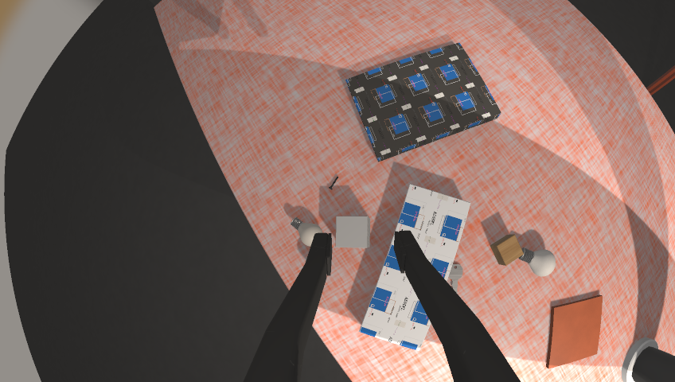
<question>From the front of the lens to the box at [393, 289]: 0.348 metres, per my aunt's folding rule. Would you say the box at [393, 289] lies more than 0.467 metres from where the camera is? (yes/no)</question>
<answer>No</answer>
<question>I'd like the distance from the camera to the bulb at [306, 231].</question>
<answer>That's 0.384 metres.</answer>
